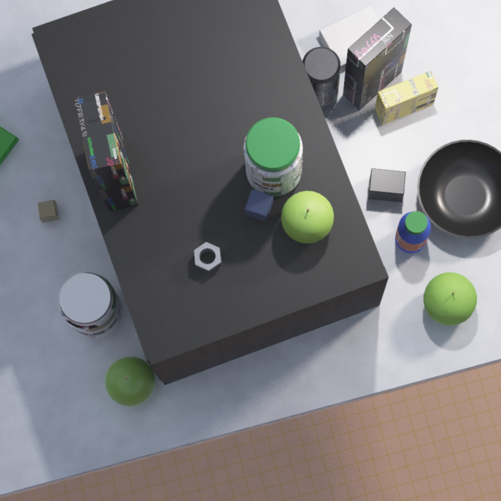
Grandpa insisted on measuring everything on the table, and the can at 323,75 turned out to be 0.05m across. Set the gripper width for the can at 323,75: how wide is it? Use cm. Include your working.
Actual size = 5.0 cm (from the question)
So the width is 5.0 cm.
